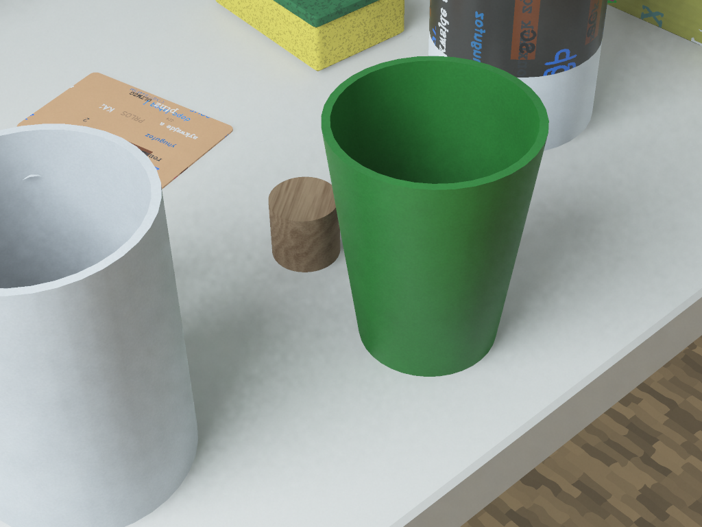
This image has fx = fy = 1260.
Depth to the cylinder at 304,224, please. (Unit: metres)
Approximately 0.484 meters.
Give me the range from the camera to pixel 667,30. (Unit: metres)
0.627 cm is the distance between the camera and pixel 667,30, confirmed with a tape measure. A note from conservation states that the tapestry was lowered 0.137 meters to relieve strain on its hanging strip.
Roughly 0.627 meters. The 0.627 cm figure must have the wrong number or unit.
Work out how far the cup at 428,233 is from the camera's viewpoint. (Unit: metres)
Its depth is about 0.401 meters.
